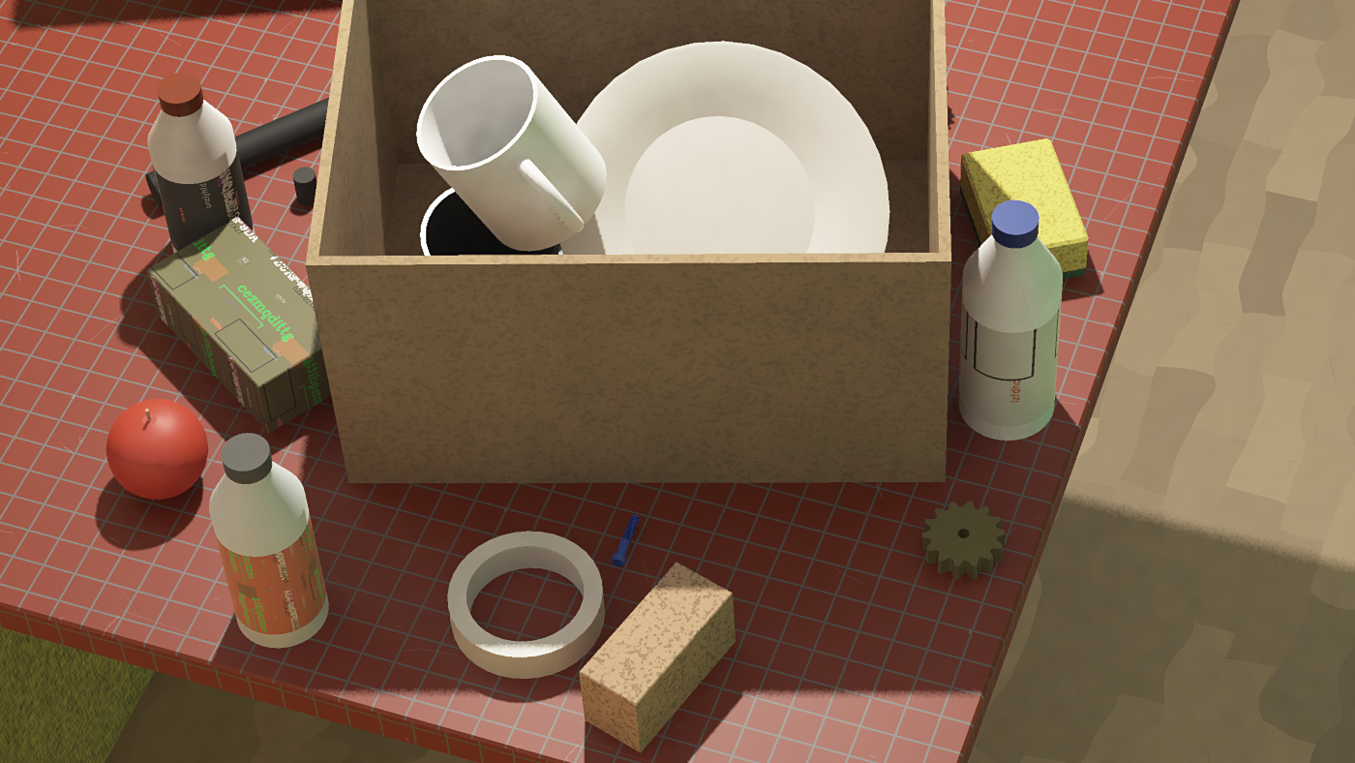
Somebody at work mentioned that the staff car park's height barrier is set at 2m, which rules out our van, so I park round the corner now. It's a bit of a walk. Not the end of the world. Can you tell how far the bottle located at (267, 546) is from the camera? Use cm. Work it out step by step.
Physical size ≈ 5.9 cm
Edges: (219, 551), (312, 529)
Size in the image = √((312 − 219)² + (551 − 529)²) = 96 px
Focal length ≈ 3280 px
Depth = focal length × physical size ÷ size in the image = 3280 × 5.9 ÷ 96 = 201.6 cm
